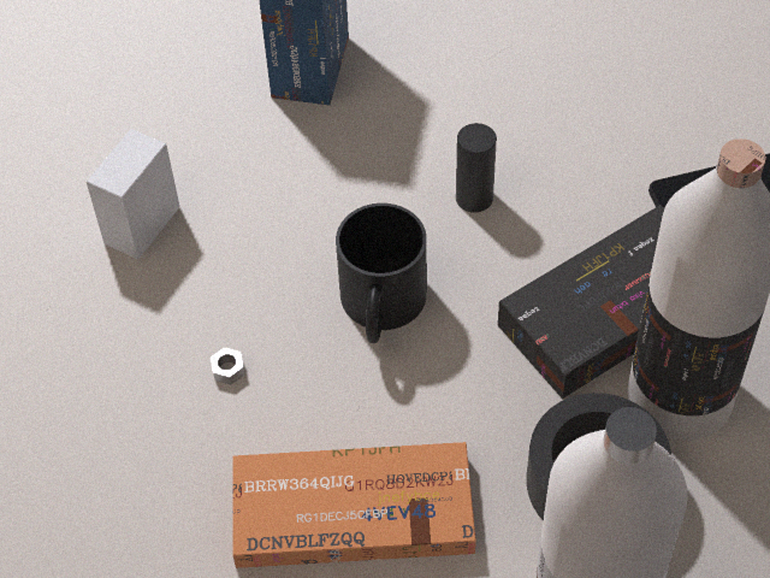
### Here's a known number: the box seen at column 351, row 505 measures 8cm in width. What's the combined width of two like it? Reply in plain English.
Going by the figure you gave, it's 16cm.

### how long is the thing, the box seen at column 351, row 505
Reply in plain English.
The overall length of the box seen at column 351, row 505 works out to 17cm.

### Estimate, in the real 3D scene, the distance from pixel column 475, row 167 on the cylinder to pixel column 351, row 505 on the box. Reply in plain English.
The distance from pixel column 475, row 167 on the cylinder to pixel column 351, row 505 on the box is 29cm.

